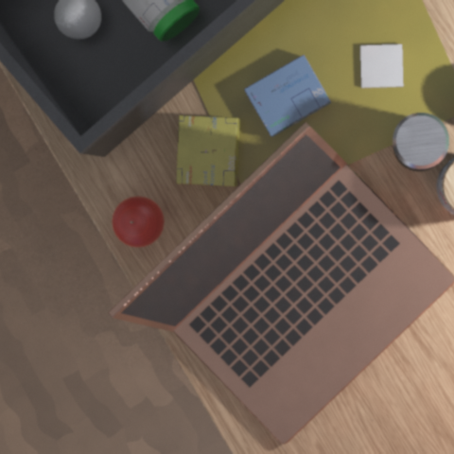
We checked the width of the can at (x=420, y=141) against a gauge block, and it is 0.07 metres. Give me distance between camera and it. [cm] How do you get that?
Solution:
Real size = 7.0 cm (from the question)
Endpoints: (392, 141), (448, 141)
Apparent size = 448 − 392 = 56 px
Focal length ≈ 1190 px
Depth = focal length × real size / apparent size = 1190 × 7.0 / 56 = 148.8 cm
